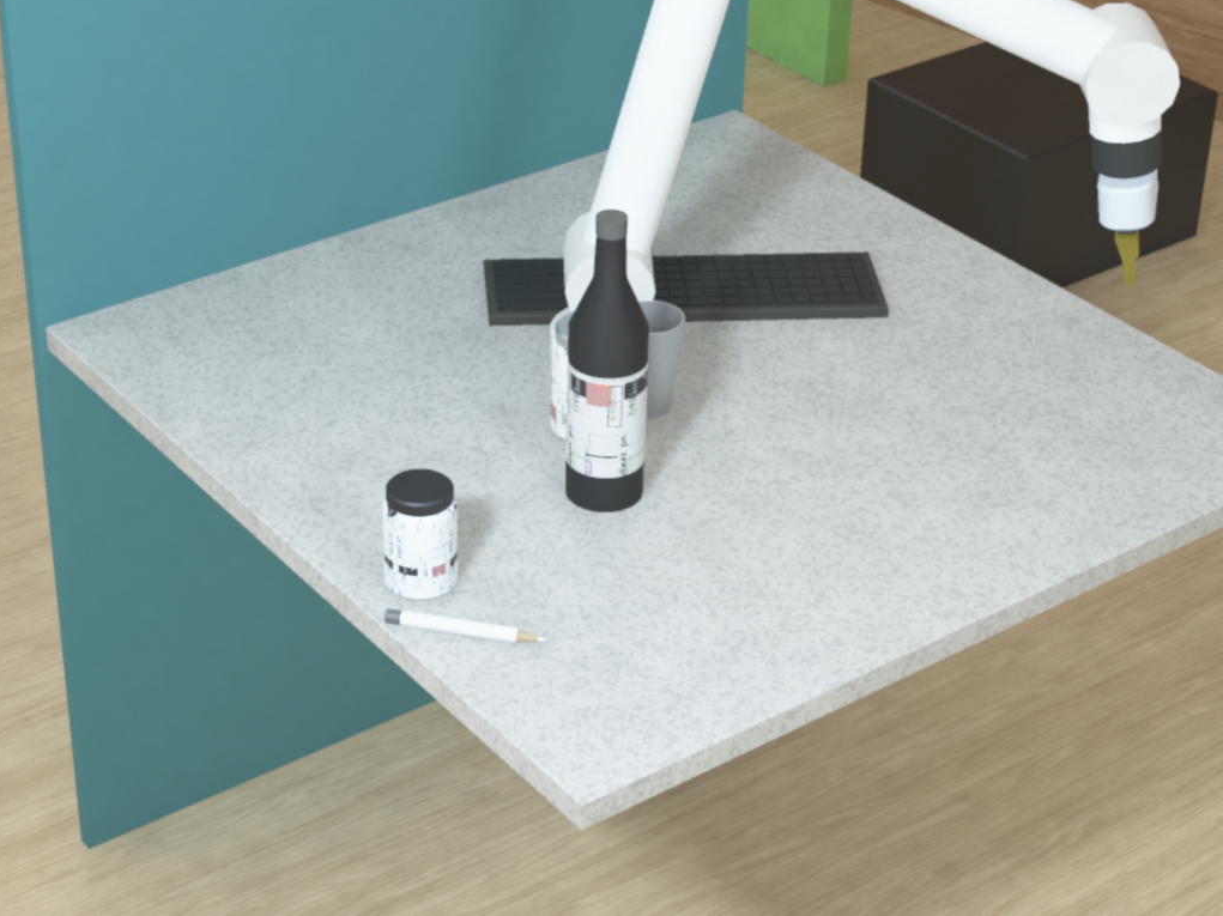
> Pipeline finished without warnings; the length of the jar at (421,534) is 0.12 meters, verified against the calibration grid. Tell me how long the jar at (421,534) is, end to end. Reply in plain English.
The span of the jar at (421,534) along its longest direction is 0.12 meters.
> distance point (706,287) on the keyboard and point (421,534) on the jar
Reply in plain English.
In the real scene, point (706,287) on the keyboard and point (421,534) on the jar are separated by 0.65 meters, point to point.
